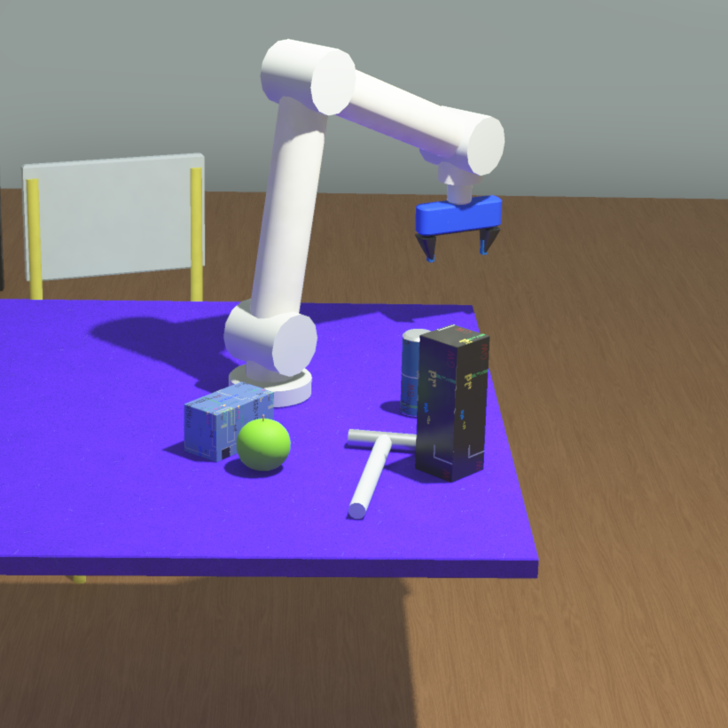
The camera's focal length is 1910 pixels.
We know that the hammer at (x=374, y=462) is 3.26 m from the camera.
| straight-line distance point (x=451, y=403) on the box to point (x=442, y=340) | 0.11 m. |
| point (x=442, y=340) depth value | 3.2 m. |
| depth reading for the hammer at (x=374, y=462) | 3.26 m. |
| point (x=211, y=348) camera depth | 3.86 m. |
